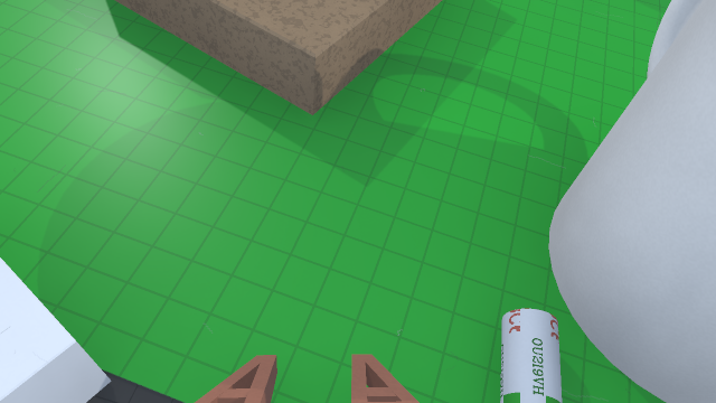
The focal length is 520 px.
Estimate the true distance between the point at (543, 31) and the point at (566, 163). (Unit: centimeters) 7.9 centimetres
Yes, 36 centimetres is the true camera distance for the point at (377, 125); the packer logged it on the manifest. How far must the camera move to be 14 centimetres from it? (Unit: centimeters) 22 centimetres
